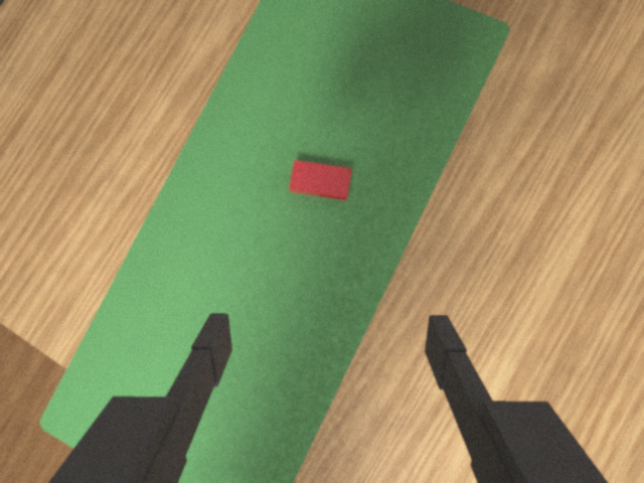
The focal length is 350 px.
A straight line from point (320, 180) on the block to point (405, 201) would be 0.09 m long.
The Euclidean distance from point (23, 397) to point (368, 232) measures 1.67 m.
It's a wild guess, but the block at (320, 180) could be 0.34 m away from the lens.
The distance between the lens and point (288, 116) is 0.39 m.
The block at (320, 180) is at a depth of 0.37 m.
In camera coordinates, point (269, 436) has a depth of 0.36 m.
